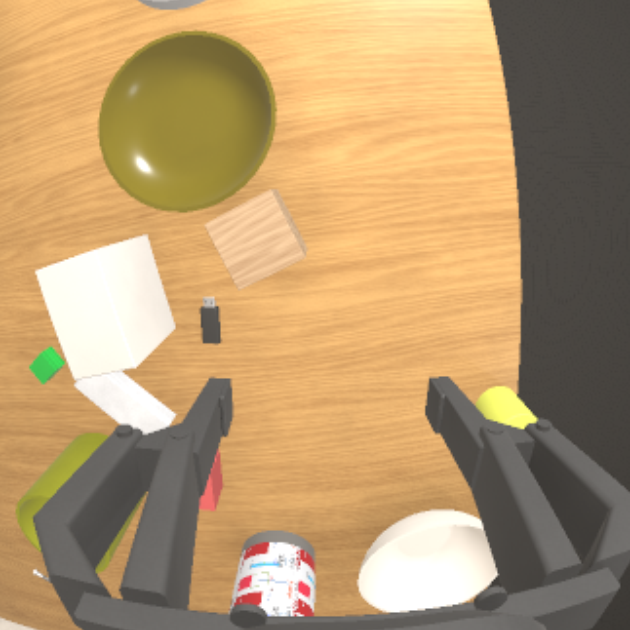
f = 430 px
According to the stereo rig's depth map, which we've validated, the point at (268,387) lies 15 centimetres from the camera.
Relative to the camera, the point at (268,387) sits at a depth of 15 centimetres.
